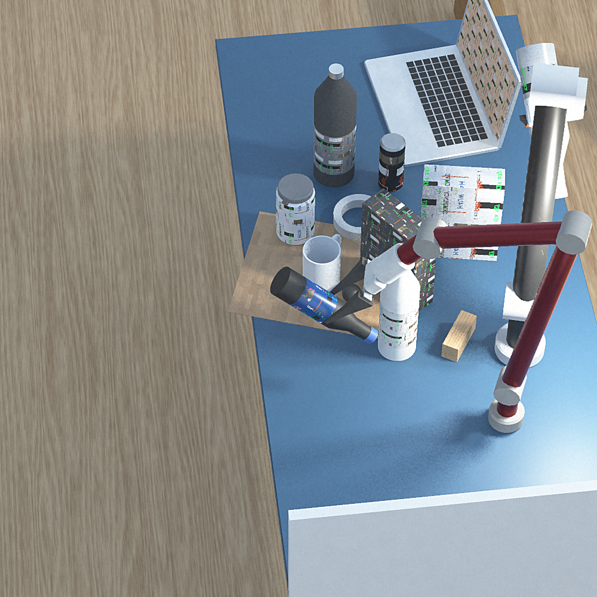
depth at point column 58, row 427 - 522 centimeters
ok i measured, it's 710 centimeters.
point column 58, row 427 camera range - 710 centimeters
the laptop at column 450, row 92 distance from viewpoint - 646 centimeters
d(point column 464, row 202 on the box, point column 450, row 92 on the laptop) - 67 centimeters
